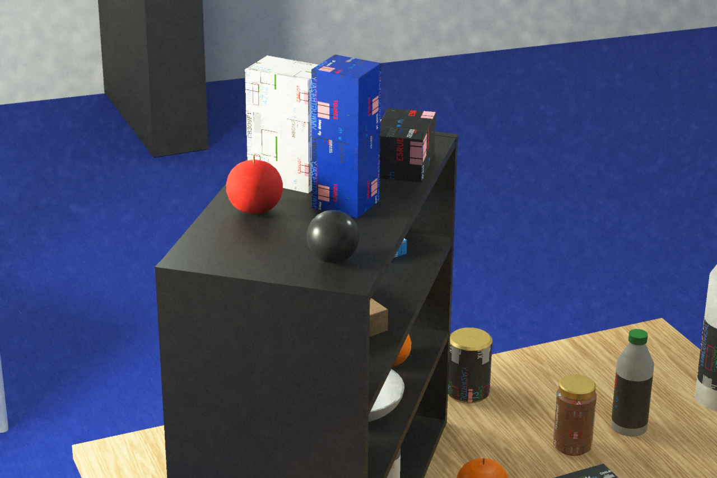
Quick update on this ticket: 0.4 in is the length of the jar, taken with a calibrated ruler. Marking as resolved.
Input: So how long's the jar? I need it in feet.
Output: About 0.4 feet, going by the photo. Is 0.4 in a typo?
